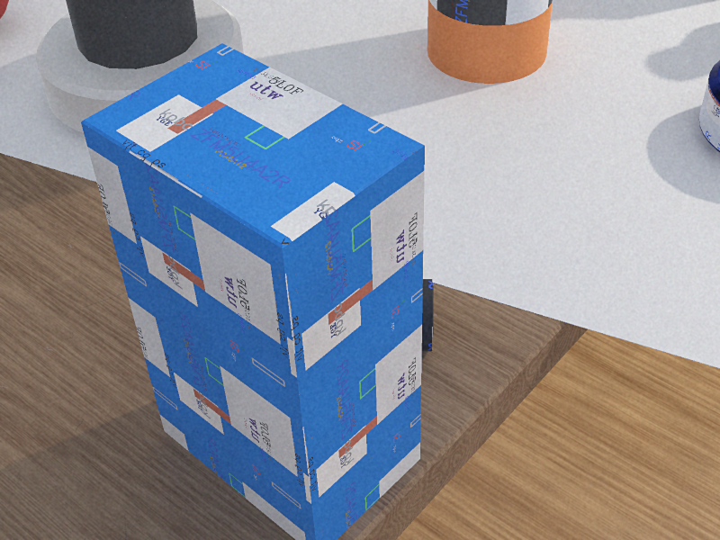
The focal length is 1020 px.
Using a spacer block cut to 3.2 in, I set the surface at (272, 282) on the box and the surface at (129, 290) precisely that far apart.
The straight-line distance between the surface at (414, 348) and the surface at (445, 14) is 9.3 in.
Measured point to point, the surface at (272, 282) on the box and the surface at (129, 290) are 3.2 in apart.
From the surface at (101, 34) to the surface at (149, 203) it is 8.8 in.
